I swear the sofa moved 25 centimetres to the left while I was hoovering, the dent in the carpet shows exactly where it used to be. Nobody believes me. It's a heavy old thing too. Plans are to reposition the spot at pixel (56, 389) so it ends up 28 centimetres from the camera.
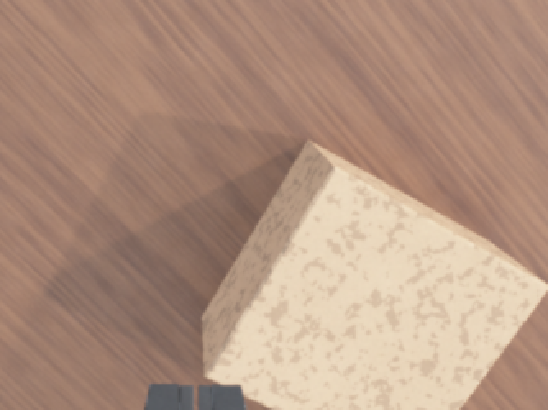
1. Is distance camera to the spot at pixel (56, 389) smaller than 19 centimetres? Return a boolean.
False
